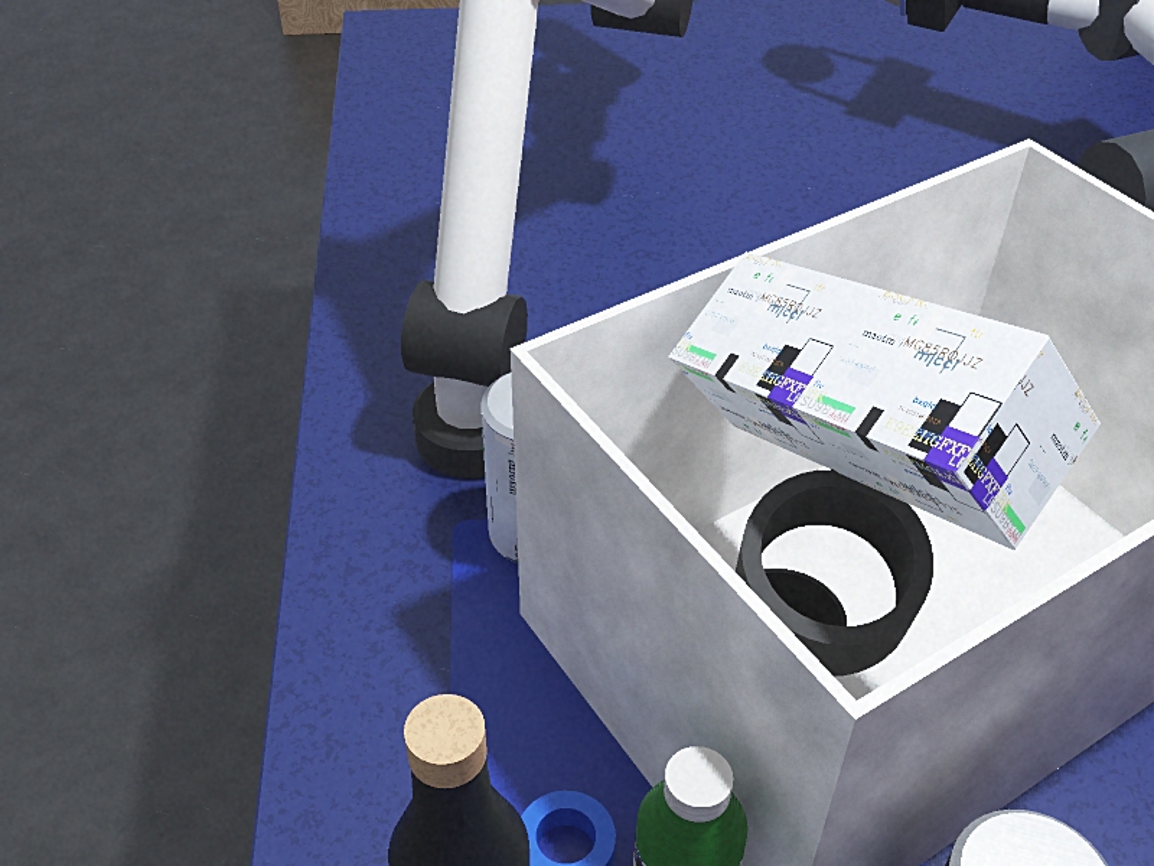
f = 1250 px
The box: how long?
203 mm

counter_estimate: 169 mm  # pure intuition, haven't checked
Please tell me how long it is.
203 mm

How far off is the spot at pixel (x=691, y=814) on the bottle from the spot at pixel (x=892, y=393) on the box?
207 mm

